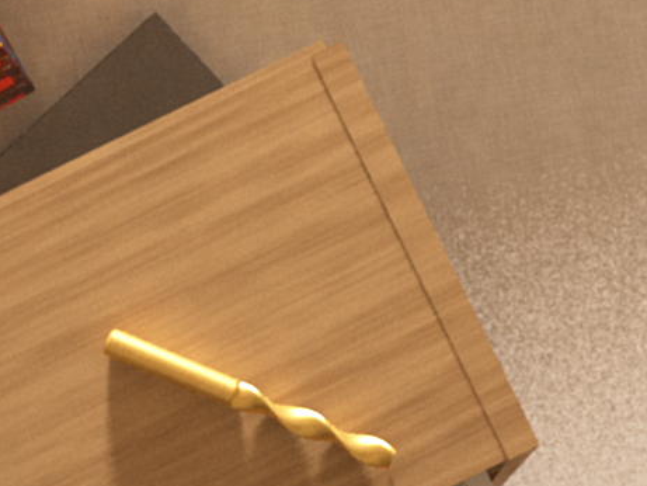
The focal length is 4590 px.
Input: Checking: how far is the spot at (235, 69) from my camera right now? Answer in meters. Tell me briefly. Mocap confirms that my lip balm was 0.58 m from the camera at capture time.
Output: Estimated at 2.25 m.
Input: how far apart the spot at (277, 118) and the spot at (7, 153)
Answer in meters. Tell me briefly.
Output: It comes to 0.66 m.
